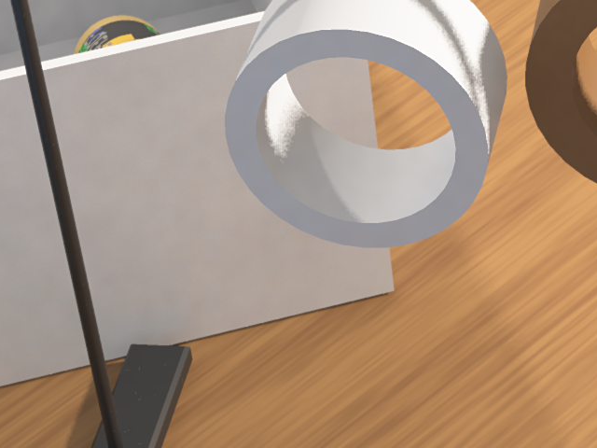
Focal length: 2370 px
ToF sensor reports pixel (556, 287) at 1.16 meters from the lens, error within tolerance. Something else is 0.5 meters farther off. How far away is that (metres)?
1.66
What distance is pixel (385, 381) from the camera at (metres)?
1.119
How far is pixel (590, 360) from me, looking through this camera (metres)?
1.114
